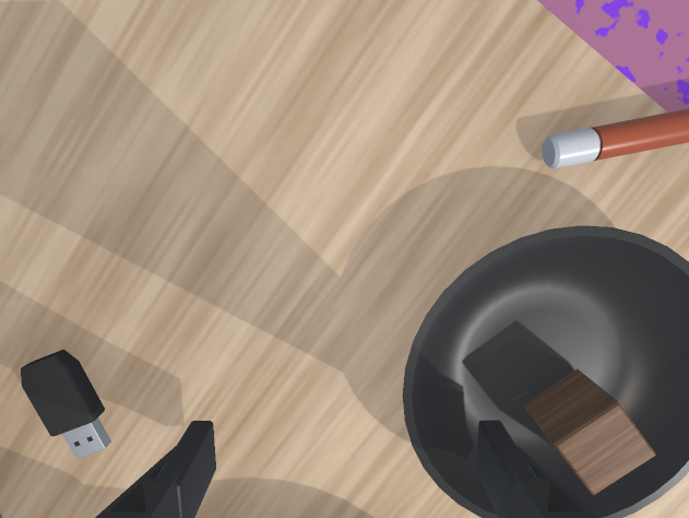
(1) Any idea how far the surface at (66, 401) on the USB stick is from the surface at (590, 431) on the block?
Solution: Roughly 17.5 cm
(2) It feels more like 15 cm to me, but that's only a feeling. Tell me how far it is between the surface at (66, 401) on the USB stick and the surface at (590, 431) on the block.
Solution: Roughly 17.5 cm
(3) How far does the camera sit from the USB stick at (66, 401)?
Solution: Roughly 14.7 cm
